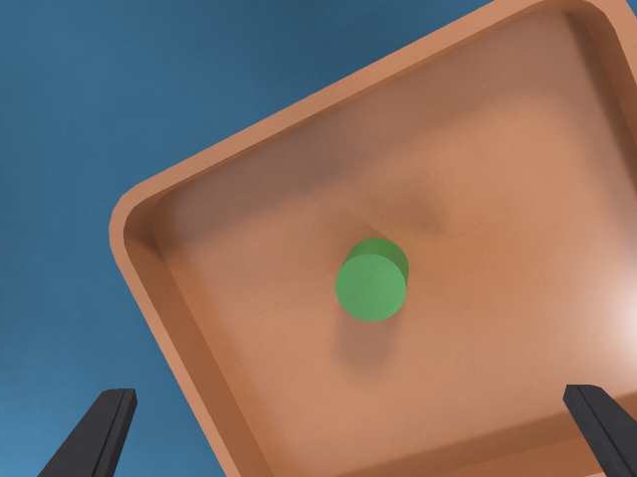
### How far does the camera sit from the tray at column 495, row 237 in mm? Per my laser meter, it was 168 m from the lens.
About 168 mm, going by the photo. Is 168 m a typo?

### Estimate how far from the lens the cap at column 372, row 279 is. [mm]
157 mm

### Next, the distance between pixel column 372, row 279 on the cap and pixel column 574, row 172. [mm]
63 mm

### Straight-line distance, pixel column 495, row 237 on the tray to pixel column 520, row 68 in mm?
47 mm

